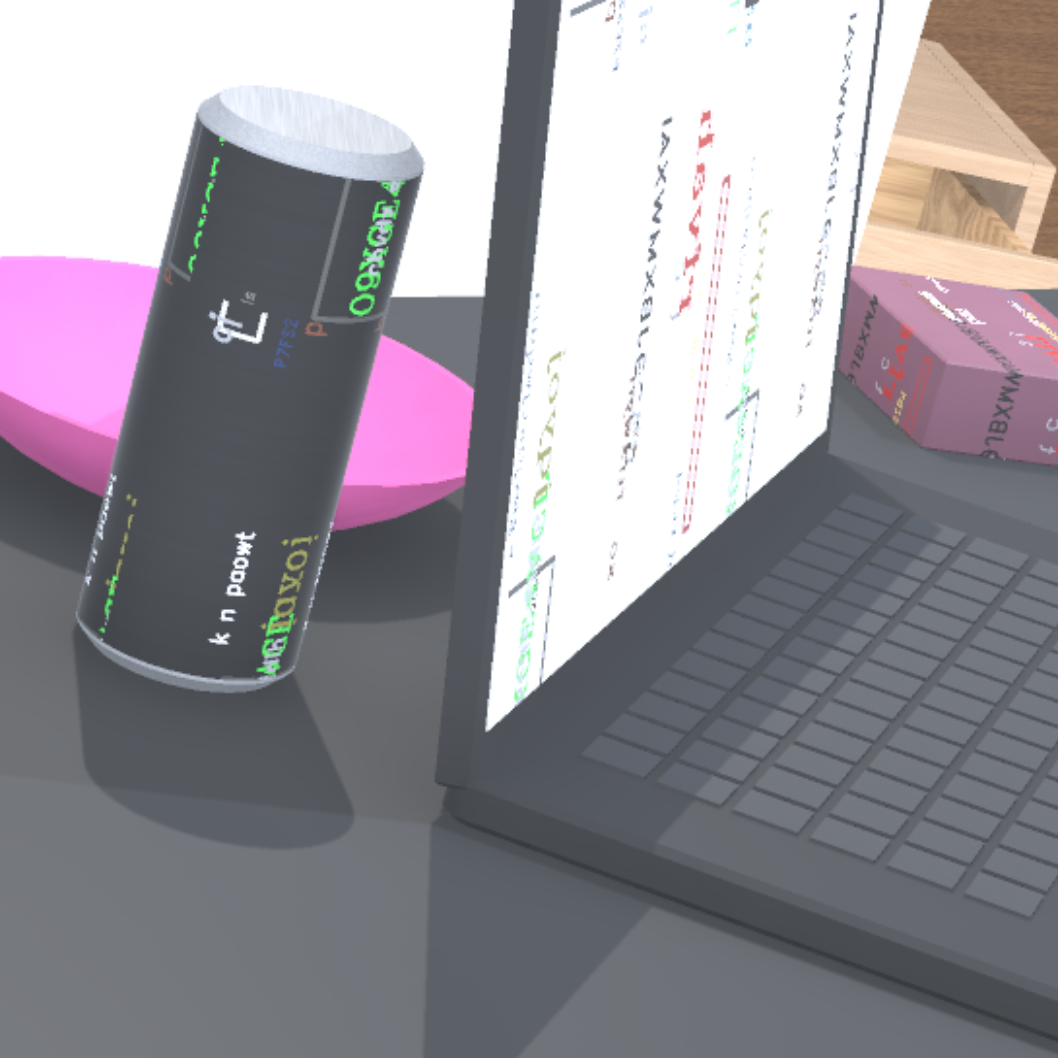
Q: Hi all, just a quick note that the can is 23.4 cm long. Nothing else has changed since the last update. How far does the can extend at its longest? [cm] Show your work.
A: Actual size = 23.4 cm, as given
So the length is 23.4 cm.
